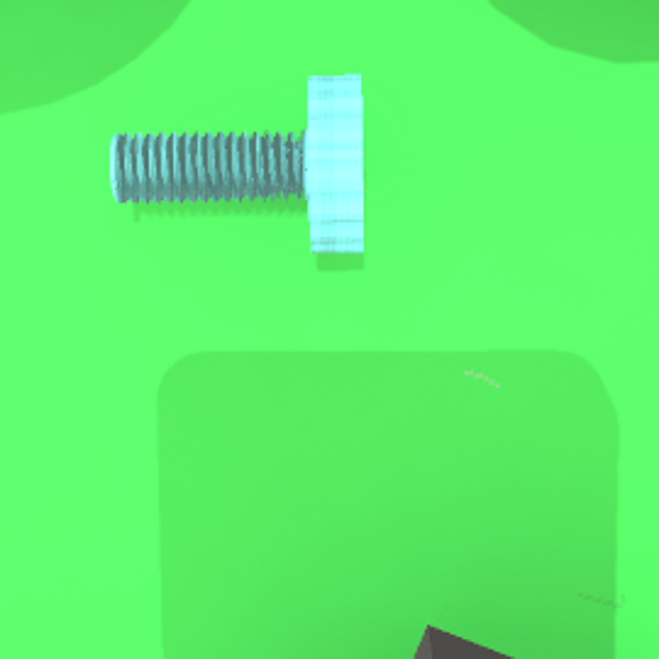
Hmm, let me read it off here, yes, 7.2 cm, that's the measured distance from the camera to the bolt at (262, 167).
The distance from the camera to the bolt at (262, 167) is 7.2 cm.
